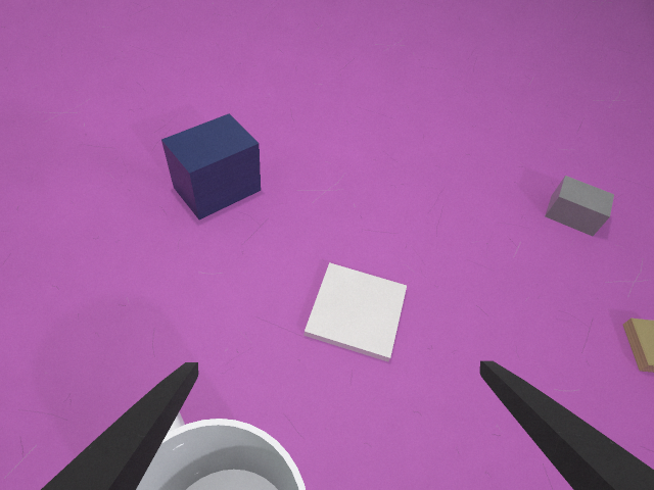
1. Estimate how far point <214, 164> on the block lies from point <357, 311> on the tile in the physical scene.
About 174 mm
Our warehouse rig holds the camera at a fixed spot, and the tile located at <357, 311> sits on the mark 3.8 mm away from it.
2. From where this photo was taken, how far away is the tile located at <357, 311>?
That 3.8 mm doesn't fit this picture. I'd estimate 380 mm.
